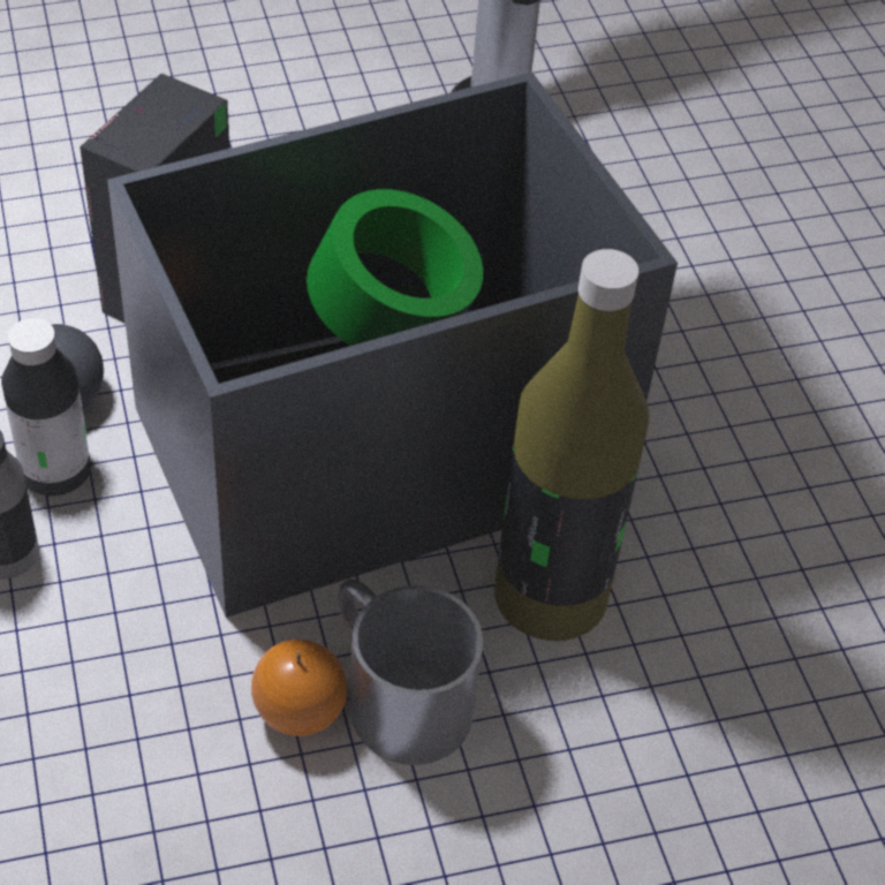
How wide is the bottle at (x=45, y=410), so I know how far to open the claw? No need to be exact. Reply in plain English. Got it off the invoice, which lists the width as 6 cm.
The physical width of the bottle at (x=45, y=410) comes out to 6 cm.
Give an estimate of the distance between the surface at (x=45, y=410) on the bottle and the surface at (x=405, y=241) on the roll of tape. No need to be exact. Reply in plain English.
From the surface at (x=45, y=410) on the bottle to the surface at (x=405, y=241) on the roll of tape it is 32 cm.
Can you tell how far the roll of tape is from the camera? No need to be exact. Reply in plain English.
Along the camera's viewing axis, the roll of tape is 139 cm out.
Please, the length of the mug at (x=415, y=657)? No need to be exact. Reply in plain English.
The longest visible dimension of the mug at (x=415, y=657) is 14 cm.
